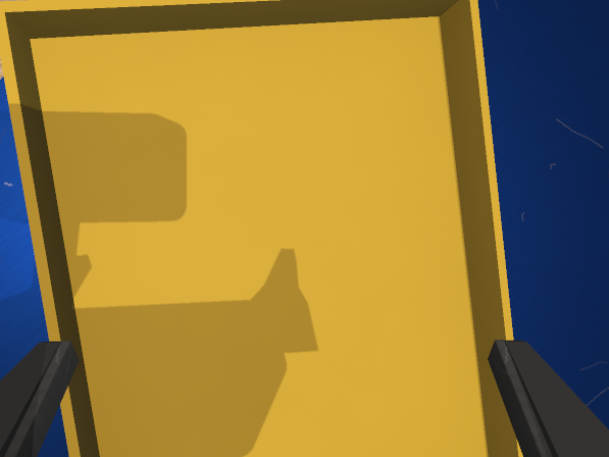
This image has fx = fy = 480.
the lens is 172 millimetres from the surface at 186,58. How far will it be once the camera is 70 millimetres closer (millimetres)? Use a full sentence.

Going by the figure you gave, it's 102 millimetres.

